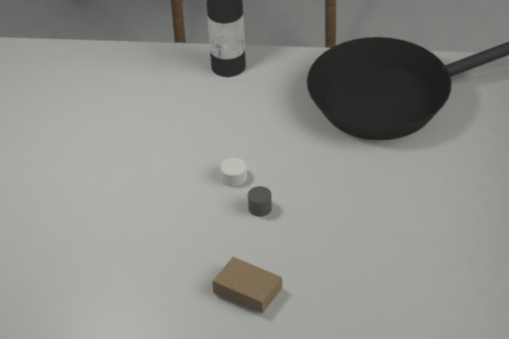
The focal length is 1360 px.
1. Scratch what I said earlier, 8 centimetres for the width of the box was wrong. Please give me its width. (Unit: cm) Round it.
6
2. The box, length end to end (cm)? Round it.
9
